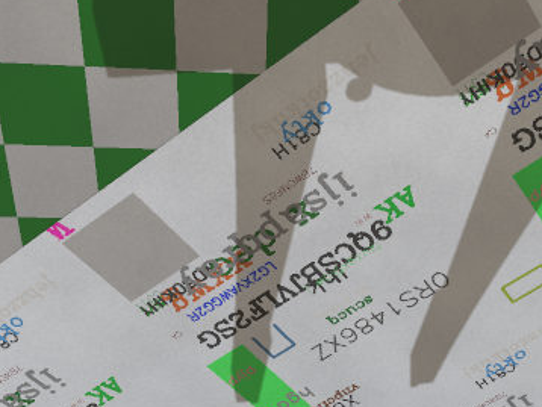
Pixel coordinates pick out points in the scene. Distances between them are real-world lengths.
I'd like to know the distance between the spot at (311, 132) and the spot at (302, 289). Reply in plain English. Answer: I'd say 4.1 cm.
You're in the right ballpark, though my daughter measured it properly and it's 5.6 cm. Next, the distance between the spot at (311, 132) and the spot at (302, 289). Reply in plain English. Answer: Using the given value, 5.6 cm.
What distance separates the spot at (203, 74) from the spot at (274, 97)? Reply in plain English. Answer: It comes to 2 cm.
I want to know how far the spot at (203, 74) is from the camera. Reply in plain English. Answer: It's 18.2 cm away.
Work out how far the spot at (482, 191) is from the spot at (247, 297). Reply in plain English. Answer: It comes to 8.2 cm.
